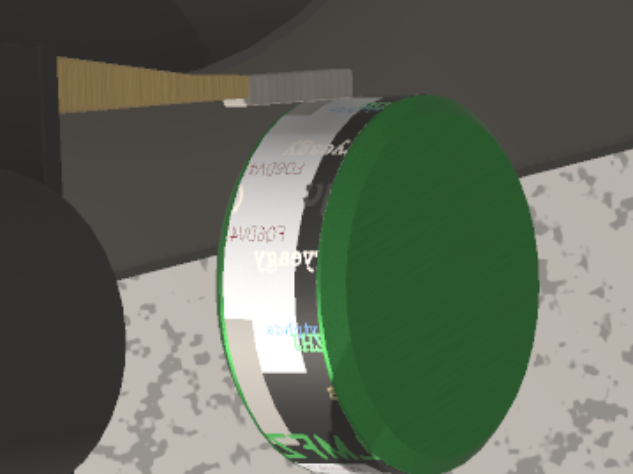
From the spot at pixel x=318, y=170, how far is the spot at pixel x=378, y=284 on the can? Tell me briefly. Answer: Around 2.8 centimetres.
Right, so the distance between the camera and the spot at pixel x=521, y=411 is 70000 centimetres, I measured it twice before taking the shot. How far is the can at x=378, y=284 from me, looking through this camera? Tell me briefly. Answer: Somewhere near 125.2 centimetres.
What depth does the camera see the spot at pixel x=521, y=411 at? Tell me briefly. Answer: It looks closer to 236.5 centimetres, so I'd double-check that 70000 centimetres.
